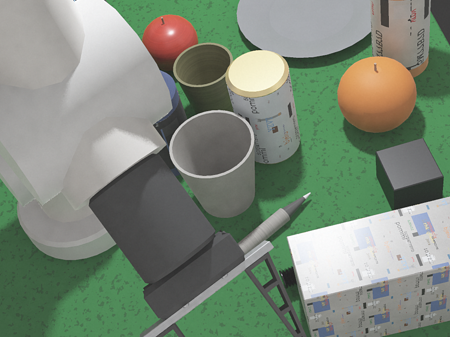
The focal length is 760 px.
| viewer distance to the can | 77.3 cm |
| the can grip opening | 6.3 cm |
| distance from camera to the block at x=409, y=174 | 75.5 cm |
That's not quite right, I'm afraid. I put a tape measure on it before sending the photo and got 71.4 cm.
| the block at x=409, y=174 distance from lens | 71.4 cm |
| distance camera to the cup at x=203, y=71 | 86.4 cm |
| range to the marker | 74.7 cm |
